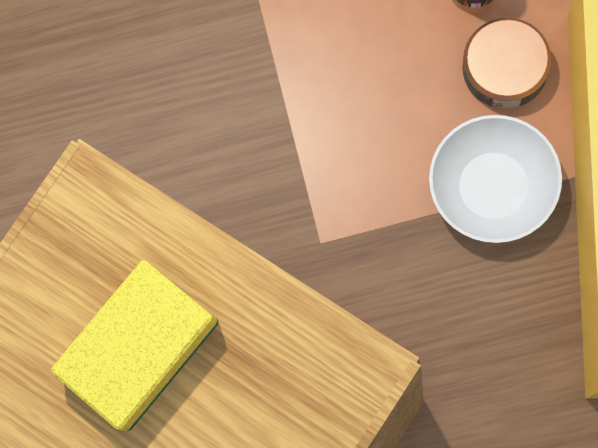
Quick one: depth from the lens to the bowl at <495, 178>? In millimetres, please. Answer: Roughly 1220 mm.
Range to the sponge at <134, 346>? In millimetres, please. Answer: I'd say 791 mm.
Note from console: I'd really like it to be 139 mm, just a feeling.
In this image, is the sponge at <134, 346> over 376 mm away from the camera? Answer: yes
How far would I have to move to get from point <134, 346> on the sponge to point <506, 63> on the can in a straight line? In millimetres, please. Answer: About 570 mm, straight-line.
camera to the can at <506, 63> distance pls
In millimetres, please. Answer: About 1210 mm from the camera.
